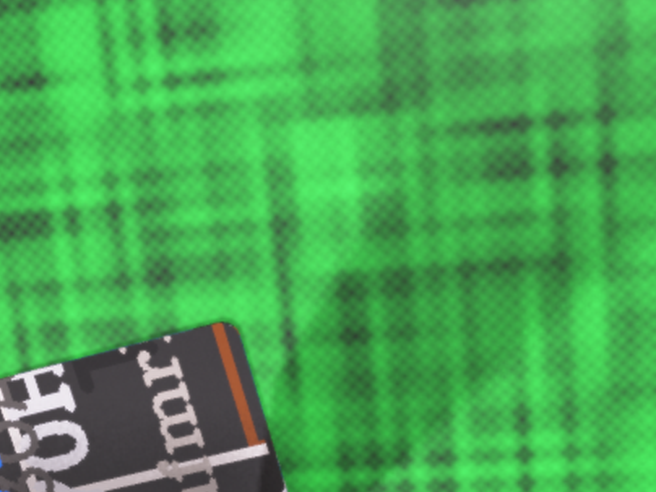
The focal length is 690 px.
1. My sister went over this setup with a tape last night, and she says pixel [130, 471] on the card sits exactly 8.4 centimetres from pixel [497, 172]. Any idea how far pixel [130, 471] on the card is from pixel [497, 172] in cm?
8.4 centimetres
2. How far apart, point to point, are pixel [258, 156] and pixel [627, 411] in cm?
7.6 centimetres
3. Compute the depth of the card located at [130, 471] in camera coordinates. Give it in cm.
12.5 centimetres
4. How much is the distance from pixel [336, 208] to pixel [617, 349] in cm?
5.2 centimetres
